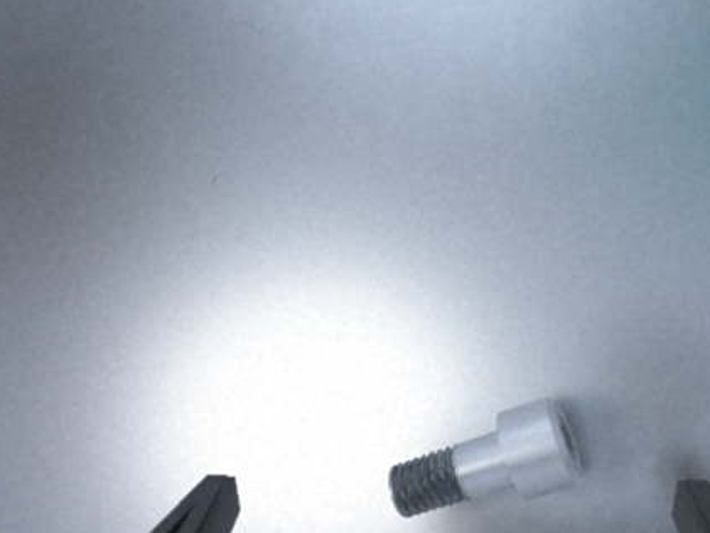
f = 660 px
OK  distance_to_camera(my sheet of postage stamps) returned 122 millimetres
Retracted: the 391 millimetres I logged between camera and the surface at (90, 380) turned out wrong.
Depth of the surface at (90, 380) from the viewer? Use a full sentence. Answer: The z-distance from the camera to the surface at (90, 380) is 259 millimetres.
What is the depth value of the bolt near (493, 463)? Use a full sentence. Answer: The camera is separated from the bolt near (493, 463) by 172 millimetres.
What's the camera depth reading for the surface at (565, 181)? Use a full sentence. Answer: The camera is separated from the surface at (565, 181) by 196 millimetres.
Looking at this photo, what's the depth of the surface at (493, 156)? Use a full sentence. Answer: The surface at (493, 156) has a depth from the camera of 207 millimetres.
